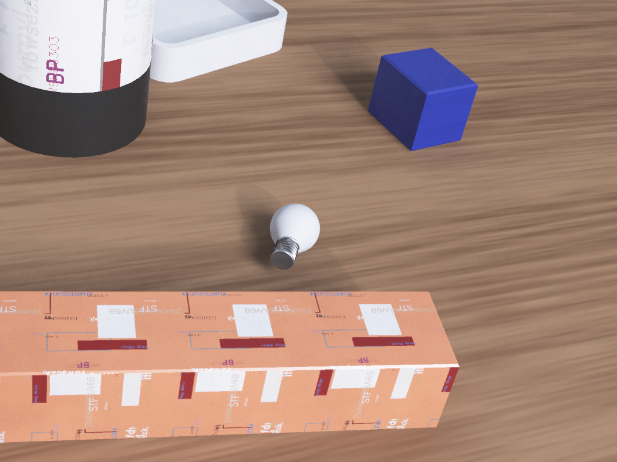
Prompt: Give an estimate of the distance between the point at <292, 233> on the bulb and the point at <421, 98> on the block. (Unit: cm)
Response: 13.9cm

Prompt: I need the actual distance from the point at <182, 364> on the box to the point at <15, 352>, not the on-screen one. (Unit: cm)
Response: 6.1cm

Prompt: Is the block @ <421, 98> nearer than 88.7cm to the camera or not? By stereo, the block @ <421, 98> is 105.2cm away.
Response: nope

